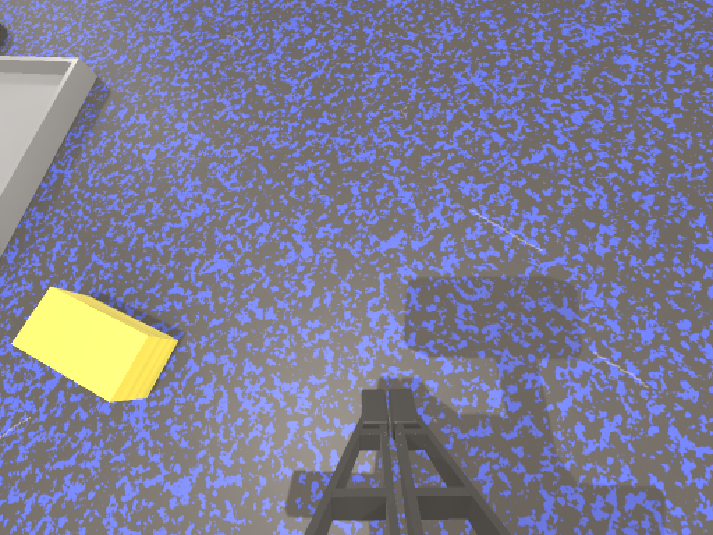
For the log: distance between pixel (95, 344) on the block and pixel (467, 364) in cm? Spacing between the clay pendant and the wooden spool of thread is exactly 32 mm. About 15.4 centimeters
